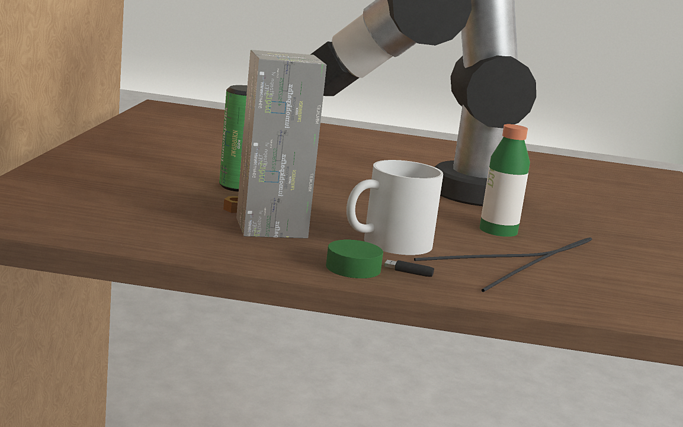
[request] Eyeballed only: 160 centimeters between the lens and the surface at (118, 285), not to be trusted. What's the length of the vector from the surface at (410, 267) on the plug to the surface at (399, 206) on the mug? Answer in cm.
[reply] 8.1 centimeters
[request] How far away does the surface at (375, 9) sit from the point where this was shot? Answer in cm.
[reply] 119.7 centimeters
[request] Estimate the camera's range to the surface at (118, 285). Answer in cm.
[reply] 291.3 centimeters
